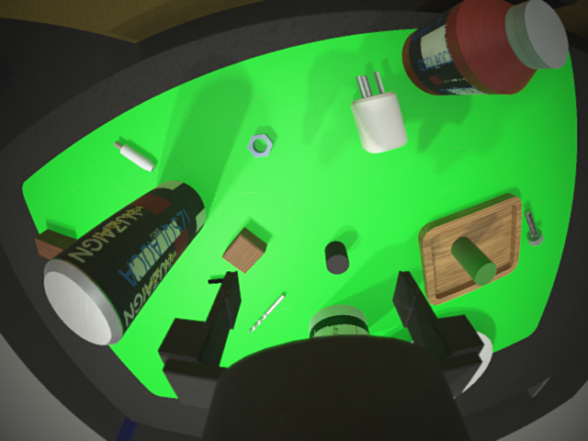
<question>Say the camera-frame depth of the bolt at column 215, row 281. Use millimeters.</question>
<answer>235 millimetres</answer>
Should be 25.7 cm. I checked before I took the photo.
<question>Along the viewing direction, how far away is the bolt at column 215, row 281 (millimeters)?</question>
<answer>257 millimetres</answer>
